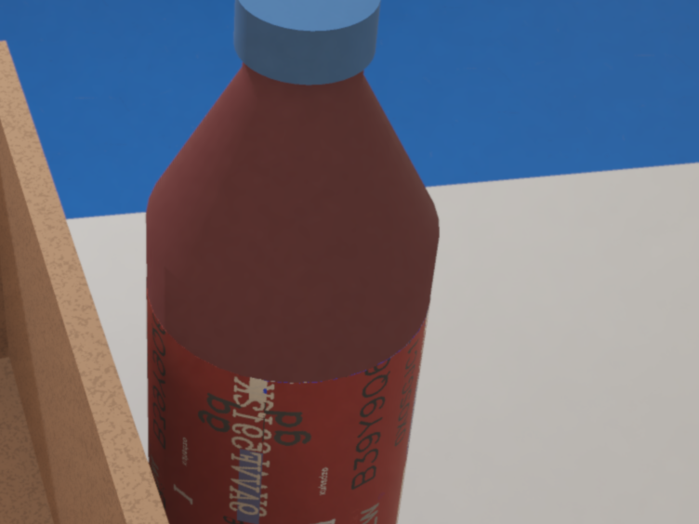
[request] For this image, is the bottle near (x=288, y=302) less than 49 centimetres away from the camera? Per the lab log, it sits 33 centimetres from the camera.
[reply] yes
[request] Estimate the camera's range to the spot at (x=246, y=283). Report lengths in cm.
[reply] 33
